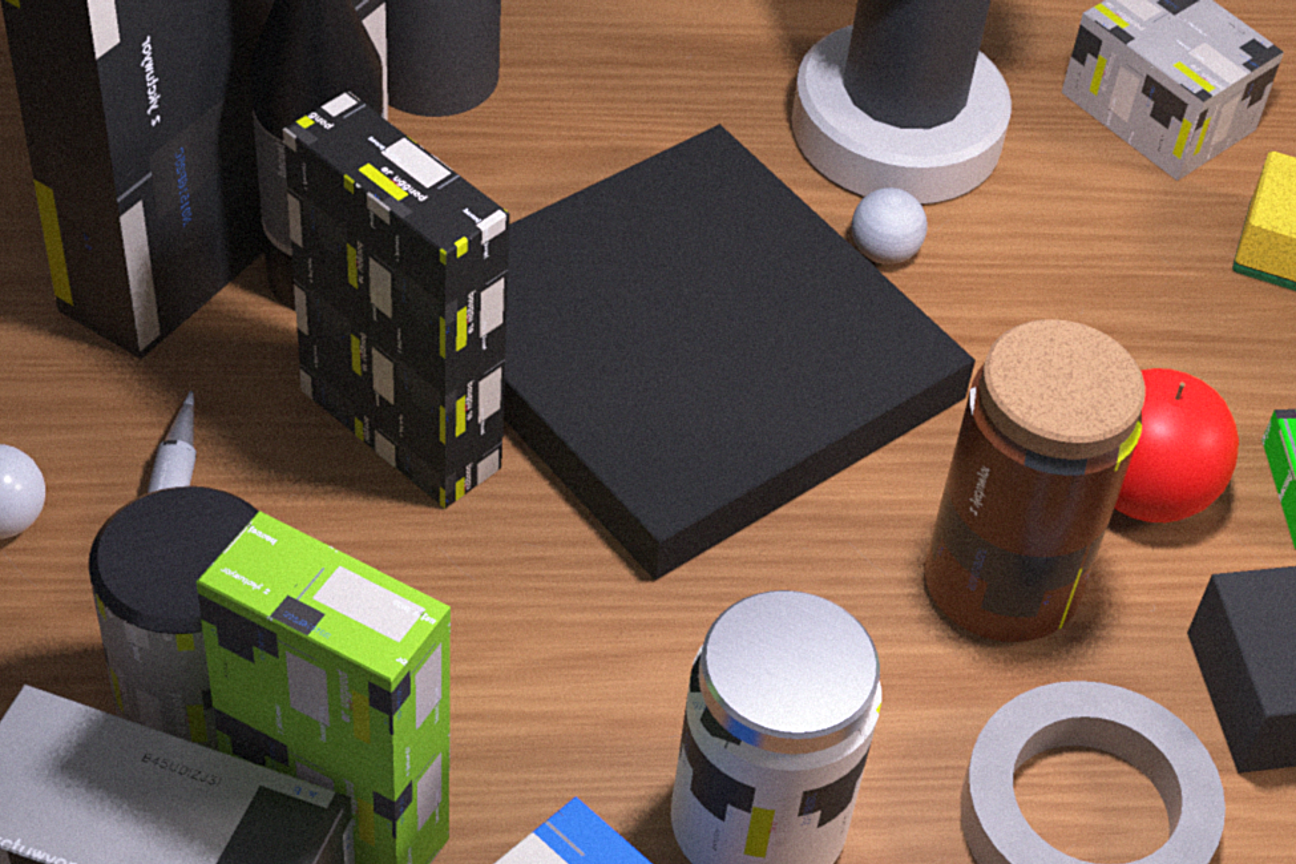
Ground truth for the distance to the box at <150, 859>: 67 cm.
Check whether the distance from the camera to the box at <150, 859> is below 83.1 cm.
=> Yes.
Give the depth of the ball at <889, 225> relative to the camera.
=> Around 91.8 cm.
